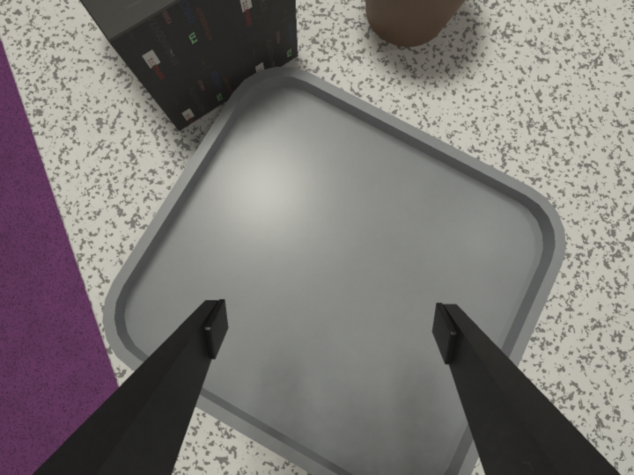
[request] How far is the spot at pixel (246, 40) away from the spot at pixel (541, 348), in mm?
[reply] Just about 283 mm.
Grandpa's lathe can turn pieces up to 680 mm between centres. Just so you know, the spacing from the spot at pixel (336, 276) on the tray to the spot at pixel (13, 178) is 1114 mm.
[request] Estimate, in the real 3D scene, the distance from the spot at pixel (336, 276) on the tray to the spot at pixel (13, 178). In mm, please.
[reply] 1114 mm
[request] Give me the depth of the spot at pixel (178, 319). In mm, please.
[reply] 252 mm from the camera.
